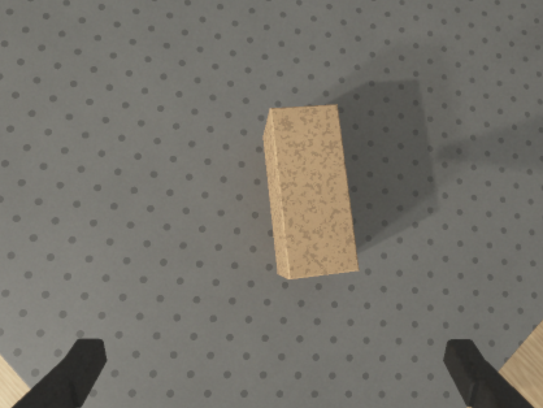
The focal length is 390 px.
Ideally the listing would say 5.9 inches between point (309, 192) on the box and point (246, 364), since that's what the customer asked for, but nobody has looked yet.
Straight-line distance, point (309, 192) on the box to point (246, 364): 4.9 inches.
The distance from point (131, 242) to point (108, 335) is 2.3 inches.
